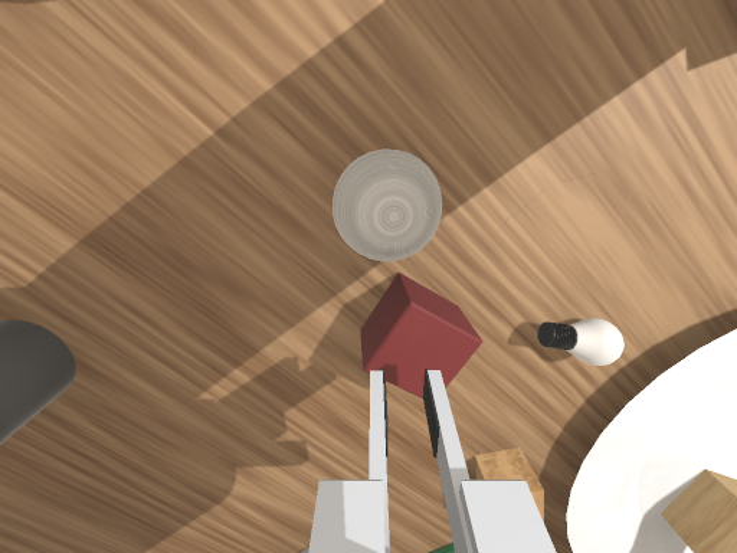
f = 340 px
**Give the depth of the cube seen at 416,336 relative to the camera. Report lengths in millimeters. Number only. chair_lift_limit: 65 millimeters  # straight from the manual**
128

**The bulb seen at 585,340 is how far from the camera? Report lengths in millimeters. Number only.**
153

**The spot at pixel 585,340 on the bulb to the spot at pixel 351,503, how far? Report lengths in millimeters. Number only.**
131

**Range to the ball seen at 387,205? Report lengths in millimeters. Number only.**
105

